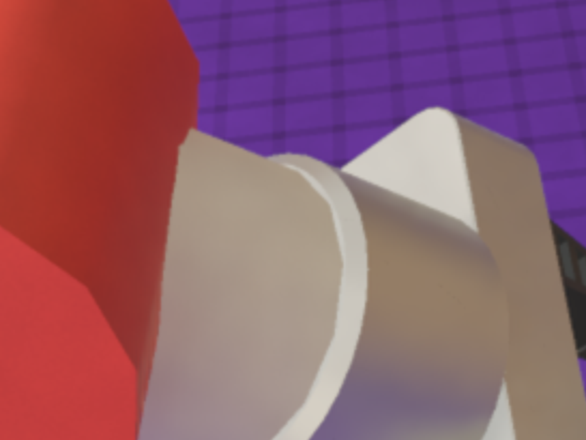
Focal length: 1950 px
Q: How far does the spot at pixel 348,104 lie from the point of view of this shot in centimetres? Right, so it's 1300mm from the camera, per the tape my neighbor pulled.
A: 130 centimeters
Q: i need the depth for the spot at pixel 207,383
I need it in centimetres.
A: 36.6 centimeters
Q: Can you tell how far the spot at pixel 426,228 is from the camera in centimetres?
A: 40.3 centimeters
